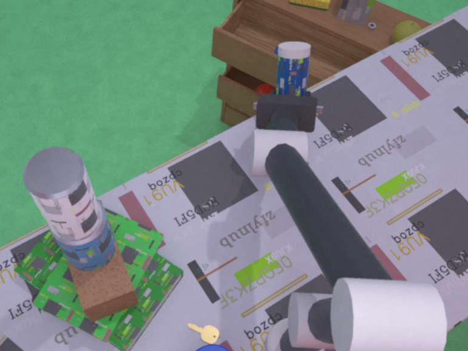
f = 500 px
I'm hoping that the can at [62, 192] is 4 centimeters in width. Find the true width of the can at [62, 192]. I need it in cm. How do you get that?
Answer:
Distance from the camera ≈ 54.6 cm
Edges: (37, 206), (88, 180)
Size in the image = √((88 - 37)² + (206 - 180)²) = 57 px
Actual size = distance from the camera · size in the image / focal length = 54.6 · 57 / 500 = 6.2 cm
